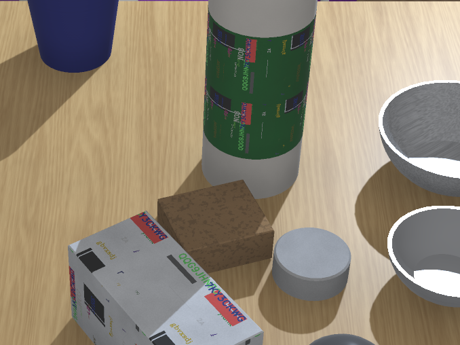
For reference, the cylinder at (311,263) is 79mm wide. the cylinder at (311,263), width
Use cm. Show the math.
Physical span ≈ 7.9 cm (given)
No estimate is needed, so the answer is 7.9 cm.
